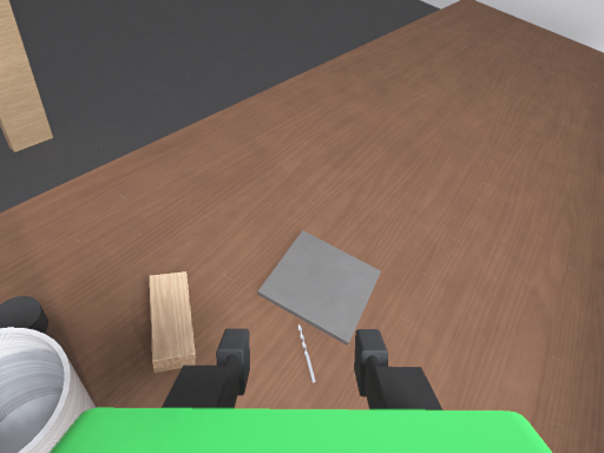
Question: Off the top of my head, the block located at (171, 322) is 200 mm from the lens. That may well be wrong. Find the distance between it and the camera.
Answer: 343 mm

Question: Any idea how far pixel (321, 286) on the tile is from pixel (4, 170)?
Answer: 1449 mm

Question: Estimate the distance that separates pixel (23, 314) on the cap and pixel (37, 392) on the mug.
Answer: 69 mm

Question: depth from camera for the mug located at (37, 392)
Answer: 295 mm

